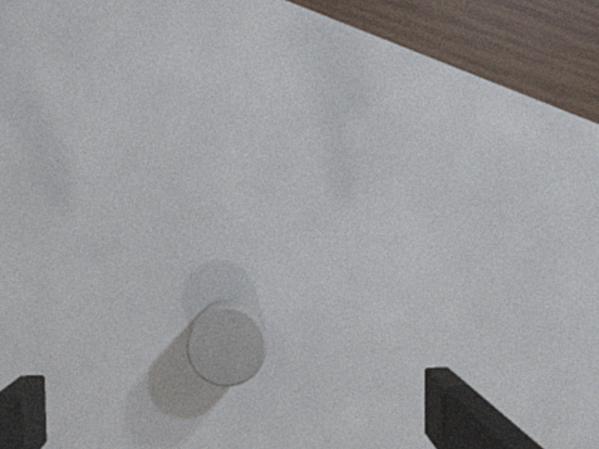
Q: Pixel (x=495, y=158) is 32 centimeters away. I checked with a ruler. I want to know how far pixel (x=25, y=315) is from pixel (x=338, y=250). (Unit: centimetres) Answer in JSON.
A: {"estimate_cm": 17.7}
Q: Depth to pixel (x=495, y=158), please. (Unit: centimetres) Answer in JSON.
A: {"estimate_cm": 32}
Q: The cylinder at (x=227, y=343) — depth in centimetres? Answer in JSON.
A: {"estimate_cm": 27.3}
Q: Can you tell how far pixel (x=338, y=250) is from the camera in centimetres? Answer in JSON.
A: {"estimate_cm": 31.3}
